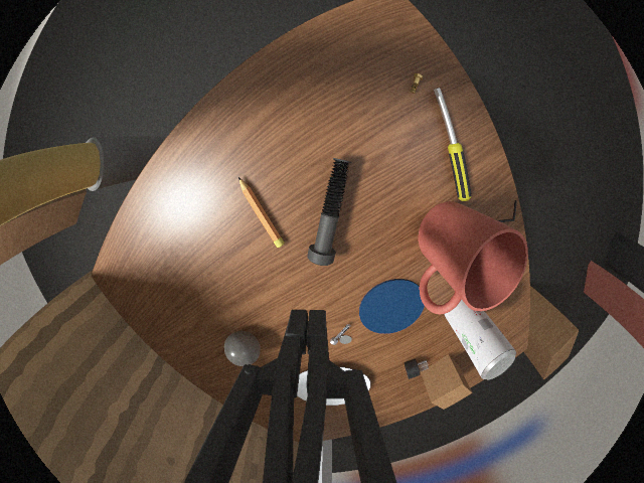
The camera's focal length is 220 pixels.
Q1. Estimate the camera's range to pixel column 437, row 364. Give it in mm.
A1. ~341 millimetres

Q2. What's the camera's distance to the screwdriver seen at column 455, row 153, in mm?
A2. ~202 millimetres

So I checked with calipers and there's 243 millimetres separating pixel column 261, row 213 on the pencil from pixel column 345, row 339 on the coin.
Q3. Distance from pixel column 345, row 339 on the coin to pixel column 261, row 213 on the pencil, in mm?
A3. 243 millimetres

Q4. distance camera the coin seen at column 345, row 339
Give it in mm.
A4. ~345 millimetres

